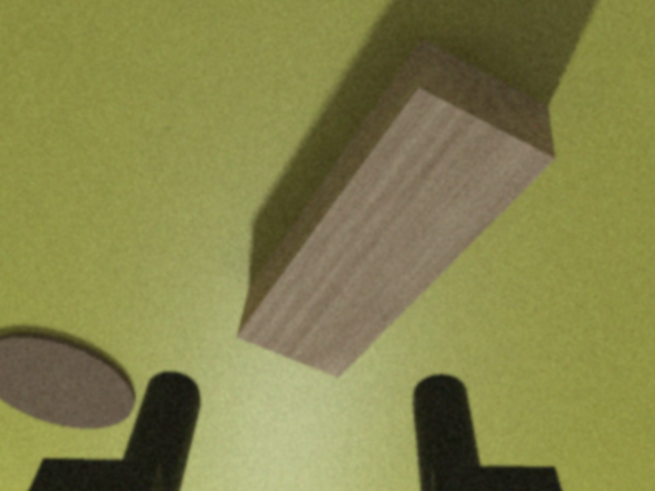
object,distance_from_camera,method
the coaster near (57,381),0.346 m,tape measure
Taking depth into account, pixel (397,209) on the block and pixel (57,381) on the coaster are 0.206 m apart.
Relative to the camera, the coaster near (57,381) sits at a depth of 0.346 m.
